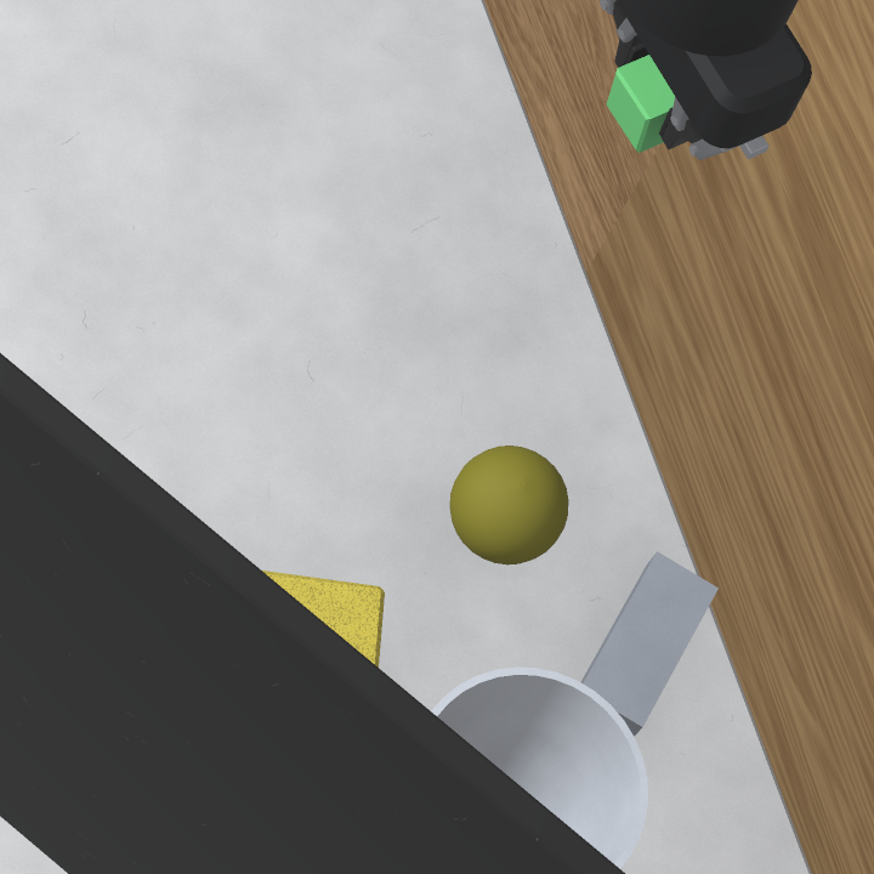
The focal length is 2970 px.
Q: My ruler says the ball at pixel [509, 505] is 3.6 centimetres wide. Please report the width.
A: 3.6 centimetres wide.
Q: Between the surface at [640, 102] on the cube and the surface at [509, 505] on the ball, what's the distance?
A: Straight line: 13.2 centimetres.
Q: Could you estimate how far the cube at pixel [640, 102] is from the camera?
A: The camera is 91.9 centimetres from the cube at pixel [640, 102].
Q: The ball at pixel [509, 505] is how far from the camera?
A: Depth: 90 centimetres.
